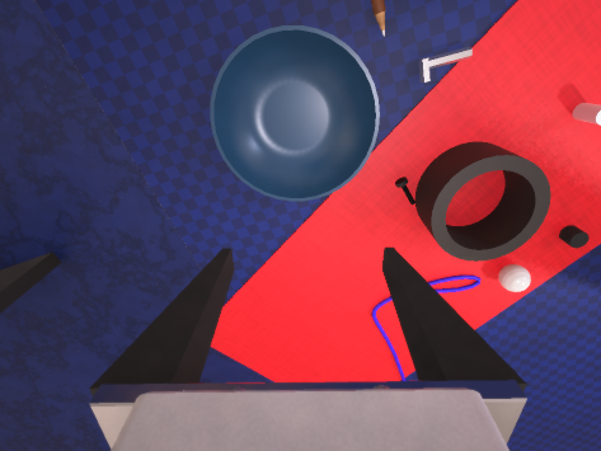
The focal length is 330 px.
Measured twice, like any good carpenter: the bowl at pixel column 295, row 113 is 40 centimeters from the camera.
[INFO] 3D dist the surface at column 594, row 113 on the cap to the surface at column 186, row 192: 50.8 centimeters
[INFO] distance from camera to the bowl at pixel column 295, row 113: 40 centimeters
